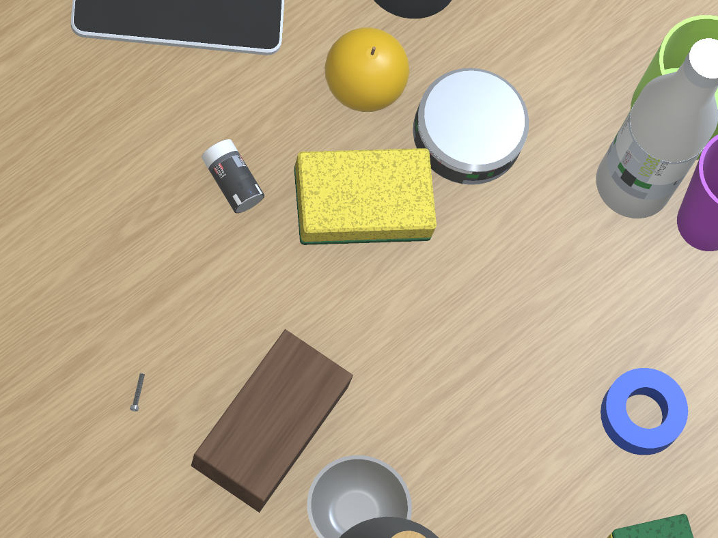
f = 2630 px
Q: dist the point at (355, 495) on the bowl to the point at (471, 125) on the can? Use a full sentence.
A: The point at (355, 495) on the bowl and the point at (471, 125) on the can are 0.3 m apart.
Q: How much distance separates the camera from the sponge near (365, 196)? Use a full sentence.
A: The sponge near (365, 196) has a depth from the camera of 1.96 m.
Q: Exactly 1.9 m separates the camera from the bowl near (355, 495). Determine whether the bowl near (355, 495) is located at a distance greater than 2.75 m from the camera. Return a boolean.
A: False
